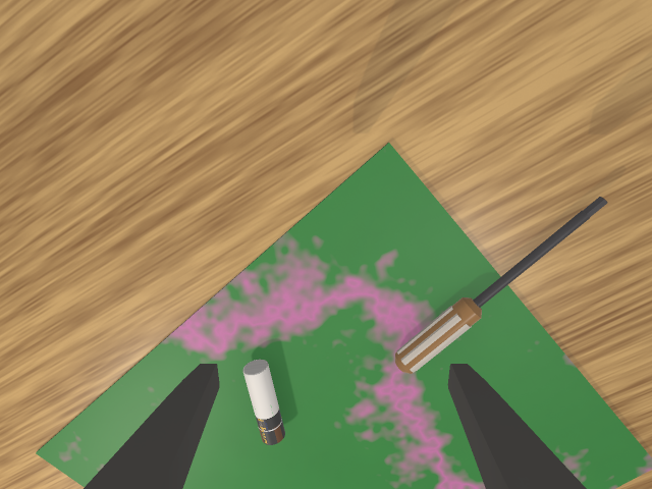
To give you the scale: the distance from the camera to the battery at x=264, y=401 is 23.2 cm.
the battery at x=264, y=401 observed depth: 23.2 cm
